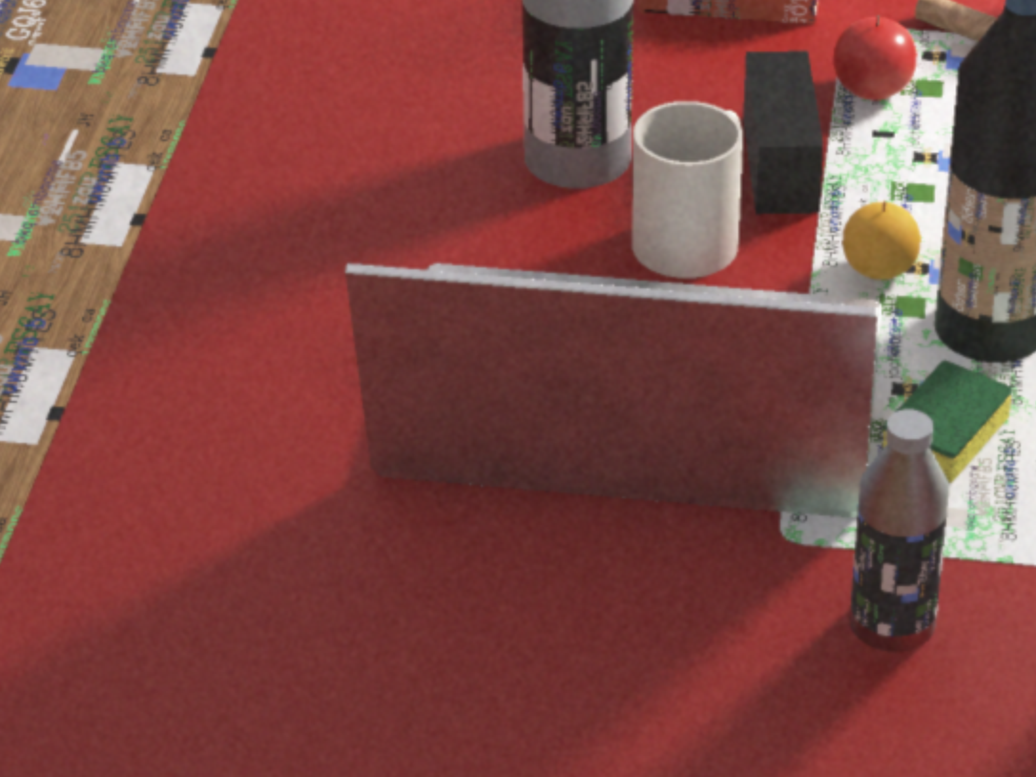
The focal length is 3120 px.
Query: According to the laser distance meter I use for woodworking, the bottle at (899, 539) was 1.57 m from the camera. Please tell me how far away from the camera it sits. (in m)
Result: 1.57 m
